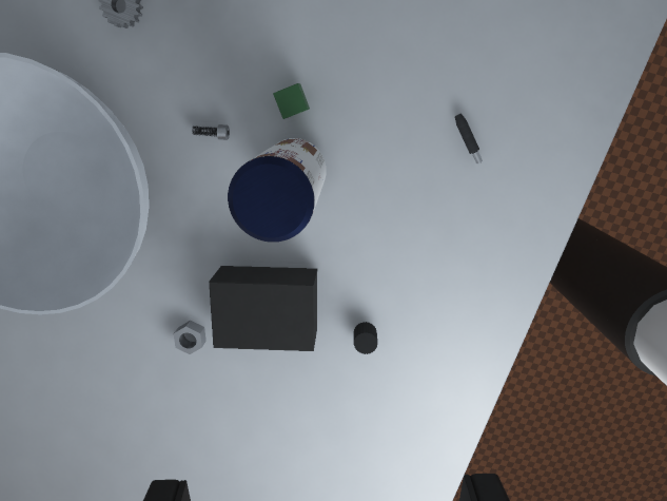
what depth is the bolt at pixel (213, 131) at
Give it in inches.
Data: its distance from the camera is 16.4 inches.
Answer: Depth: 16.4 inches.
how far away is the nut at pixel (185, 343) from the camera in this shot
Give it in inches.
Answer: 19 inches.
